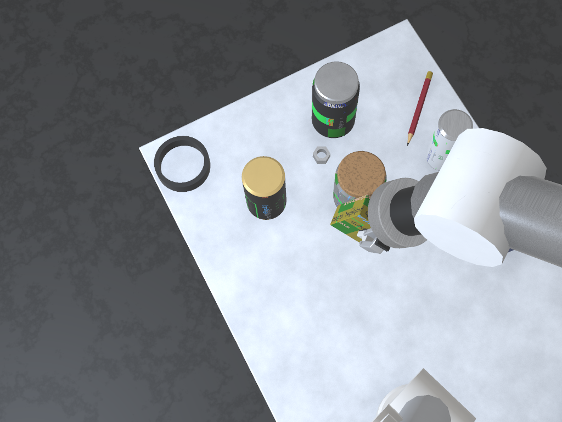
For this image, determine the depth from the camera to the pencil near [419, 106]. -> The camera is 136 cm from the pencil near [419, 106].
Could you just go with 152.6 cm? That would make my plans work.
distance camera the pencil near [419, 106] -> Depth: 136 cm.
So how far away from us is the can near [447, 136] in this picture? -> Its depth is about 120.9 cm.
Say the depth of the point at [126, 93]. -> Depth: 240.6 cm.
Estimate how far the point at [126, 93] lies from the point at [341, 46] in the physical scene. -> It comes to 66.6 cm.
